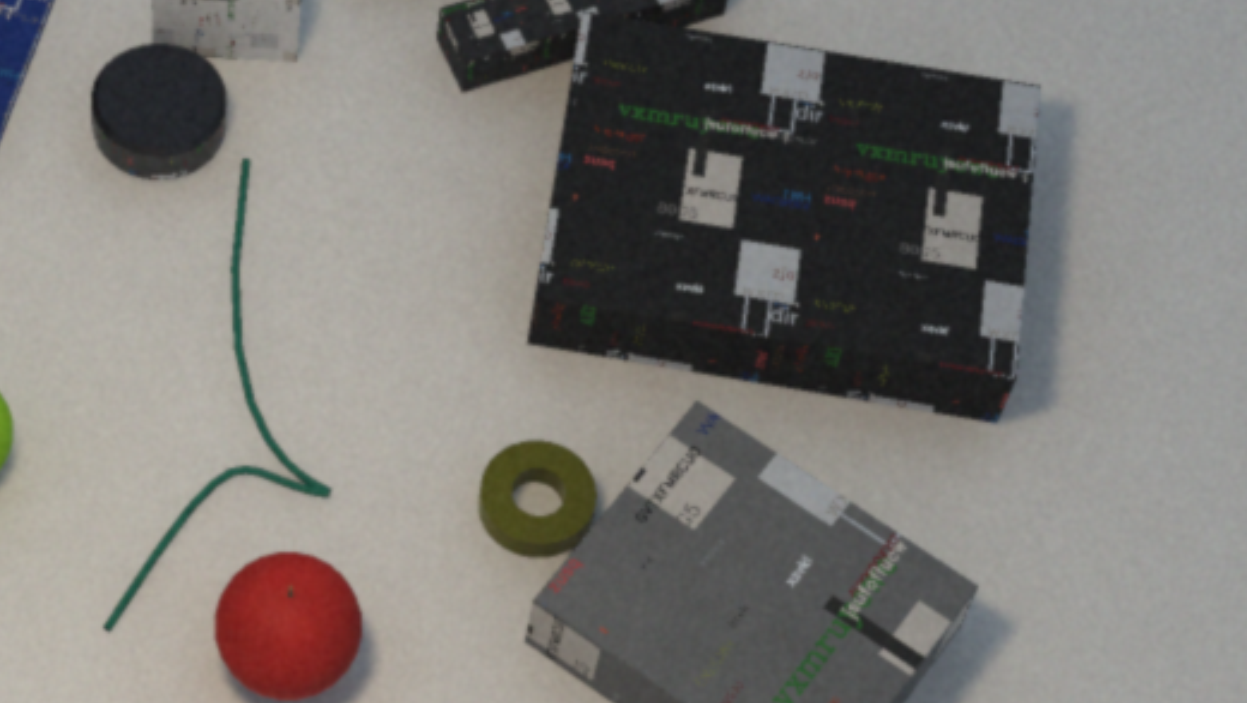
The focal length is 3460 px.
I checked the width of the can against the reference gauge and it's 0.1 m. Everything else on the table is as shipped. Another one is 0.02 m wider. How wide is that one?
0.12 m

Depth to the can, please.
2.58 m

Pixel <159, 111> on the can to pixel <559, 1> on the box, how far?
0.32 m

